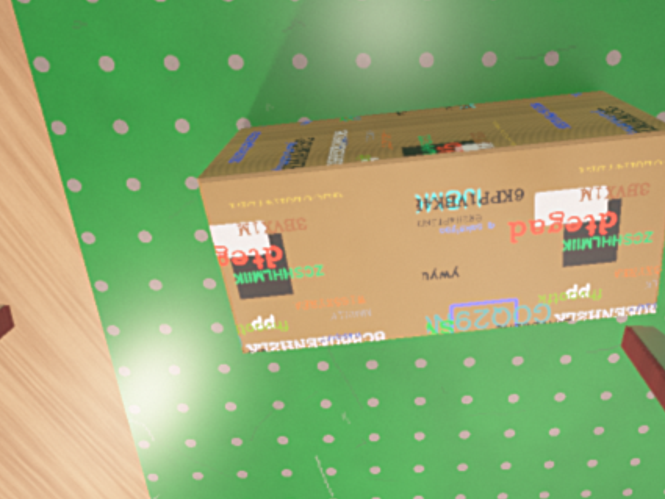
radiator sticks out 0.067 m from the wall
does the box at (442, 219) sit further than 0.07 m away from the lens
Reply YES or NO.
YES
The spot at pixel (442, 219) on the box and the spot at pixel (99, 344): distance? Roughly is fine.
0.14 m
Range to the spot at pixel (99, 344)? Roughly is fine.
0.2 m
